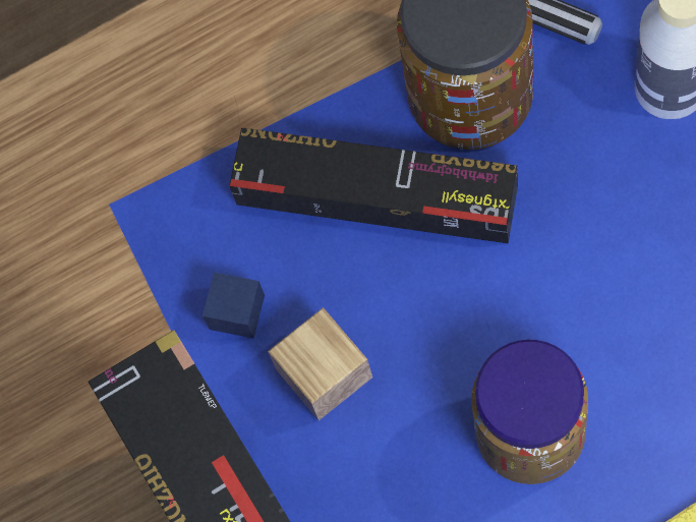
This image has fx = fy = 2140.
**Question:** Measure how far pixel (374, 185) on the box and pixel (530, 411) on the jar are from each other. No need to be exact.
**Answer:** 0.2 meters.

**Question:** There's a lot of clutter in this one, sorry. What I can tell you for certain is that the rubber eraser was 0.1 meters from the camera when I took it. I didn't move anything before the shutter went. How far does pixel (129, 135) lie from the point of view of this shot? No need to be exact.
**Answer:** 1.5 meters.

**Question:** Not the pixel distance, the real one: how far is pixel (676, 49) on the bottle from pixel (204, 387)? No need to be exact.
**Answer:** 0.4 meters.

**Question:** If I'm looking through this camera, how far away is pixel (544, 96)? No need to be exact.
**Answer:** 1.5 meters.

